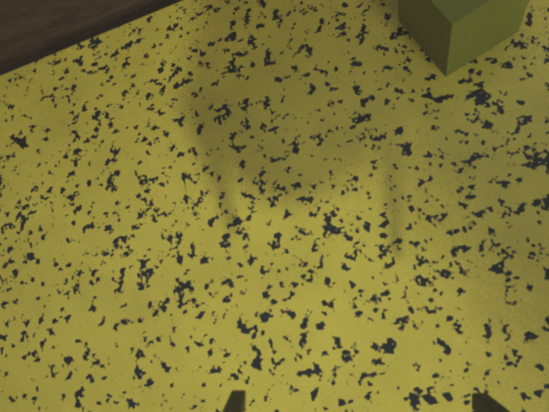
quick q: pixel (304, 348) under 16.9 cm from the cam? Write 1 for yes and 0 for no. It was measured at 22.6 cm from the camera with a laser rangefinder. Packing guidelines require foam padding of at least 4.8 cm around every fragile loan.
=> 0
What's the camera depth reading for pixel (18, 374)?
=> 25.8 cm
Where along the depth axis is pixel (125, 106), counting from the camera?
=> 29 cm
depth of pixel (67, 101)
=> 30.2 cm
